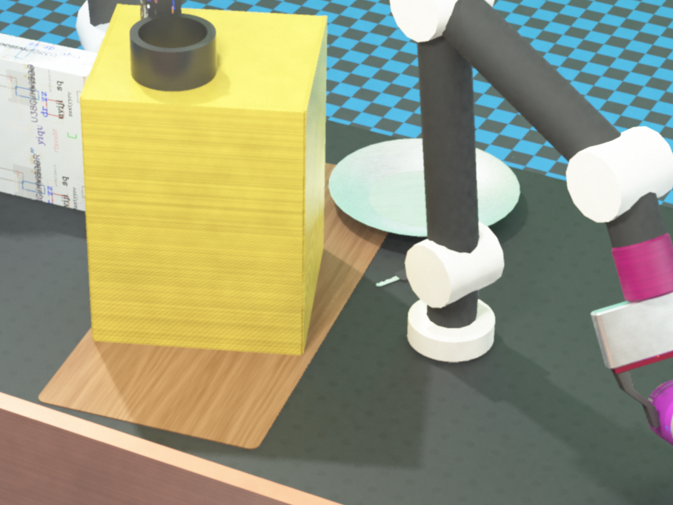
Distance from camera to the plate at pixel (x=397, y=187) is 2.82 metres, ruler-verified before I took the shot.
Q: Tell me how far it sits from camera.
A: 2.82 metres
